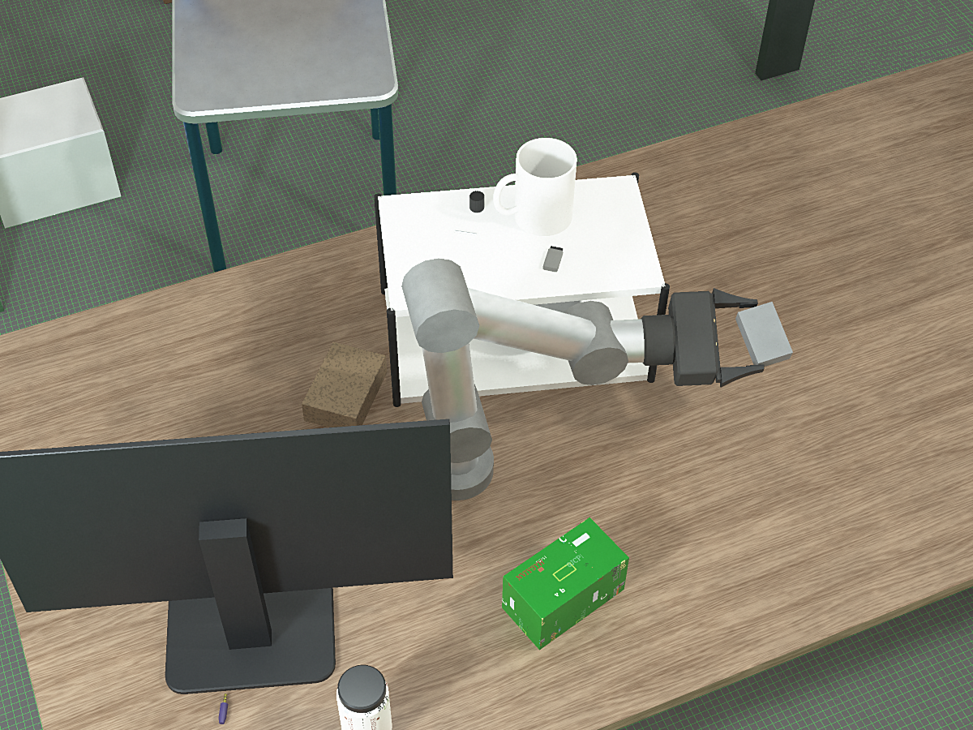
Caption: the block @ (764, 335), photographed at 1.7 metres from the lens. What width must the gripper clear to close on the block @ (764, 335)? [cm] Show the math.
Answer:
Depth: about 170.0 cm (from the question)
Opposite edges: (745, 342), (782, 327)
Size in pixels = sqrt((782 - 745)^2 + (342 - 327)^2) = 40 px
Focal length: about 1440 px
True size = depth * size in pixels / focal length = 170.0 * 40 / 1440 = 4.7 cm
